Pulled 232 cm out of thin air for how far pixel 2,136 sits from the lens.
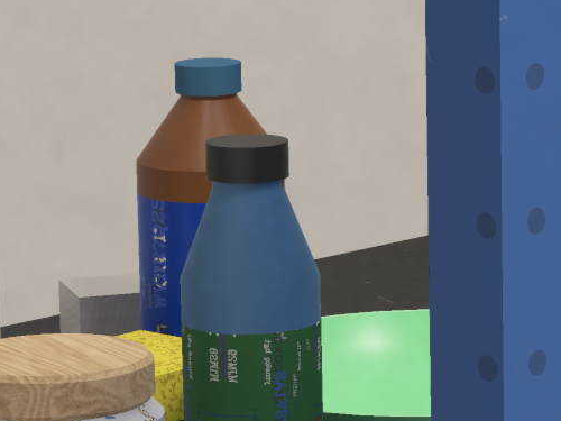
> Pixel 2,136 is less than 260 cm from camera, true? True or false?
False.
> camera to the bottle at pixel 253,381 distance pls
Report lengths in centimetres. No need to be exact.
129
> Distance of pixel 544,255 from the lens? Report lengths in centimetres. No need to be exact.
72
